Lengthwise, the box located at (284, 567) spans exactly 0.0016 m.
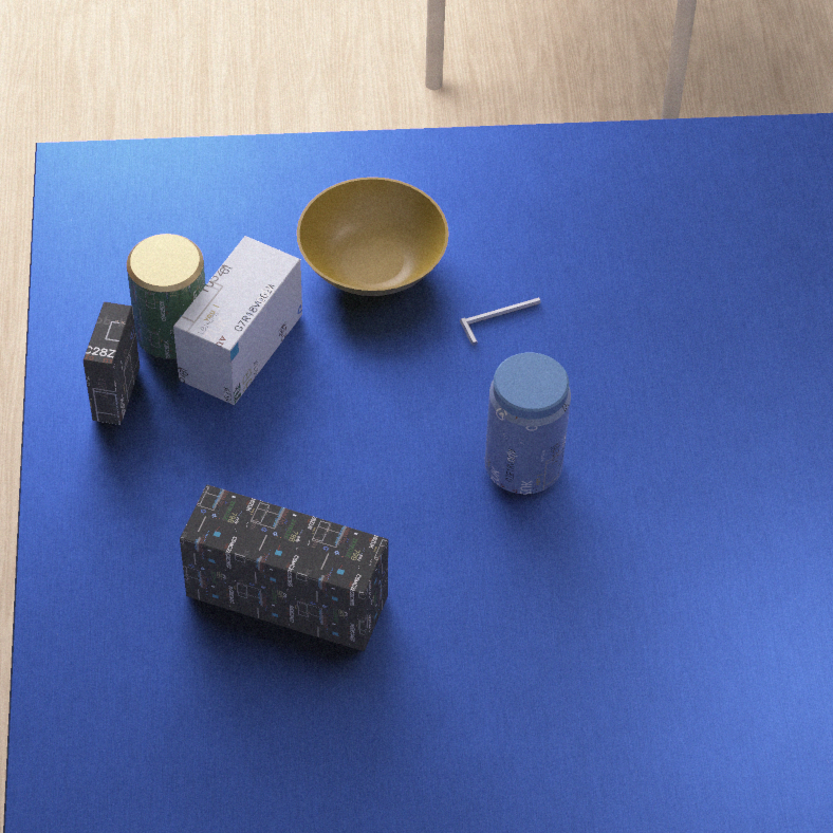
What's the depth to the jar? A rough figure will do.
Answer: about 2 m
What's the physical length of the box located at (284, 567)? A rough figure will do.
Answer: I think there's been a mix-up: it looks like 0.2 m, not 0.0016 m.
